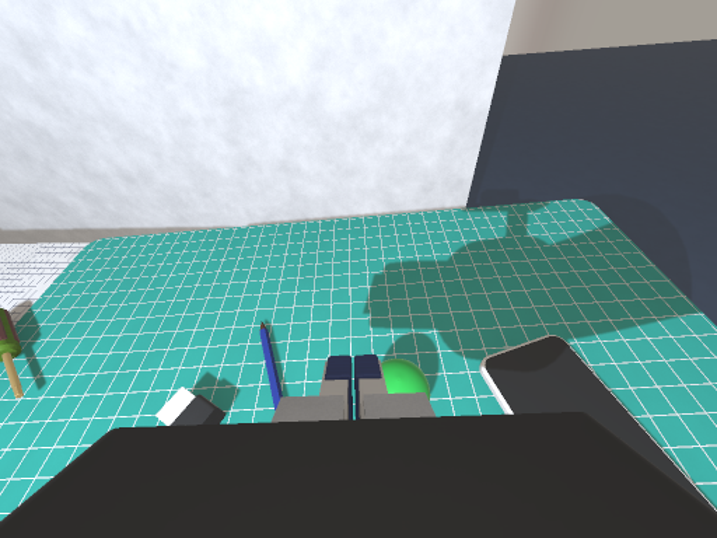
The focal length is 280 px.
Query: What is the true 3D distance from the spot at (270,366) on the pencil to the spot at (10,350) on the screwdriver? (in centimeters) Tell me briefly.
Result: Around 22.5 cm, point to point.
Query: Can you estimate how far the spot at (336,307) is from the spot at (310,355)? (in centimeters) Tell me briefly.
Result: 4.8 cm or so.
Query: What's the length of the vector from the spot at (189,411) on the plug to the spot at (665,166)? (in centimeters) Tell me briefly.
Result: I'd say 263.8 cm.
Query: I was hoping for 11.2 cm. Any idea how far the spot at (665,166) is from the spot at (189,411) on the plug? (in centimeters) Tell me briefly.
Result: The distance is about 263.8 cm.
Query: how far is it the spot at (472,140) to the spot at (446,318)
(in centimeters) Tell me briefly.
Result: Roughly 46.2 cm in a straight line.
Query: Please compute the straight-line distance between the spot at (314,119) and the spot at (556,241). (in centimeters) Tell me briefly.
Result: I'd say 46.9 cm.
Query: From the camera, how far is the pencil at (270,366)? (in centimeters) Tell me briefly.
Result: 21.2 cm from the camera.
